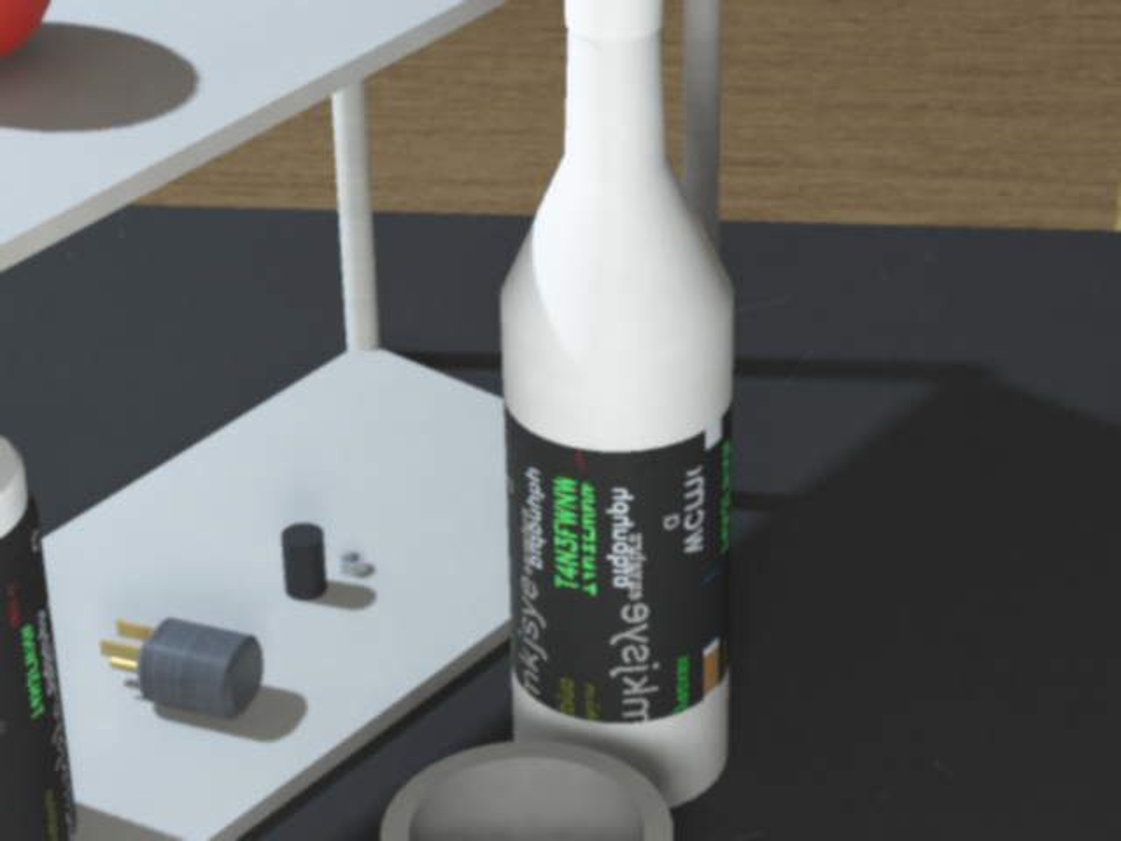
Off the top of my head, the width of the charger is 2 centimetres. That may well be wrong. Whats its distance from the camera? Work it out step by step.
Real size ≈ 3.0 cm
Edge pixels: (171, 705), (189, 623)
Size in pixels = √((189 − 171)² + (705 − 623)²) = 84 px
Focal length ≈ 3200 px
Depth = focal length × real size / size in pixels = 3200 × 3.0 / 84 = 114.3 cm
